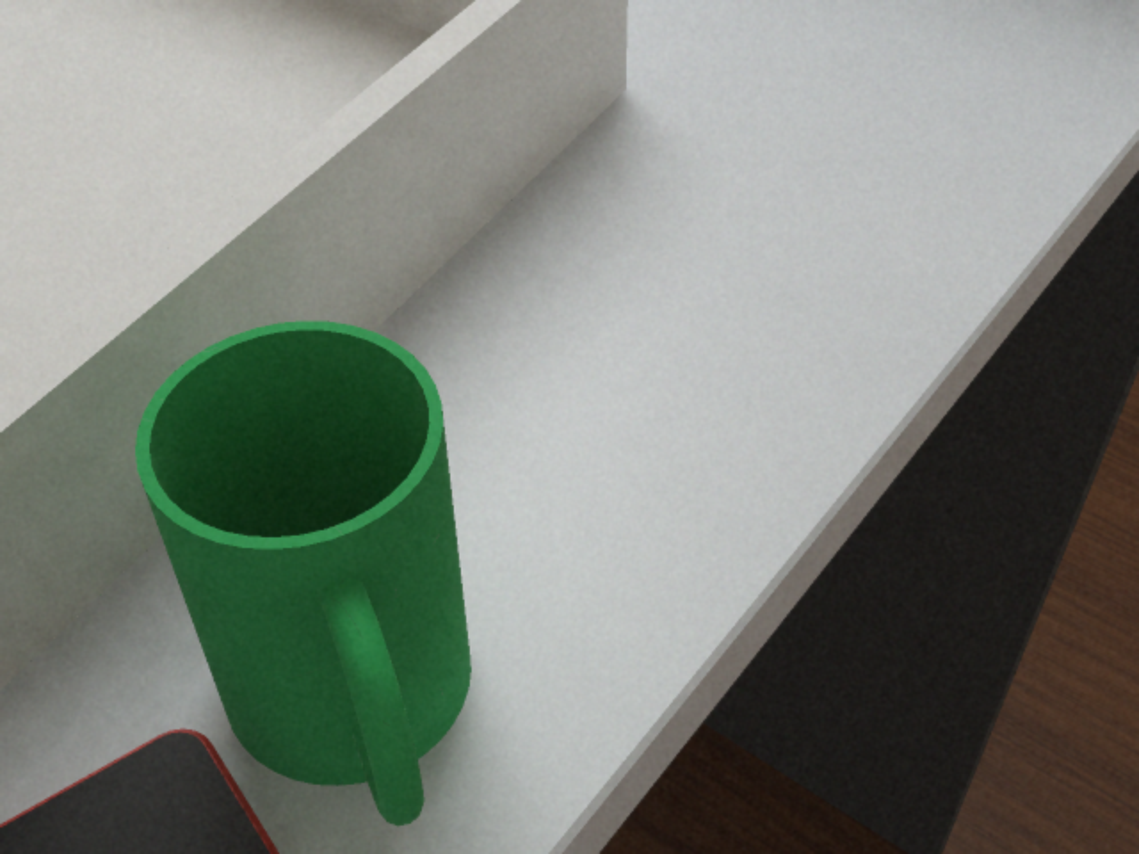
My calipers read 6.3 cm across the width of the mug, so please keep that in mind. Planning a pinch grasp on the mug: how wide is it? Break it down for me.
Real size ≈ 6.3 cm, as given
Answer: 6.3 cm
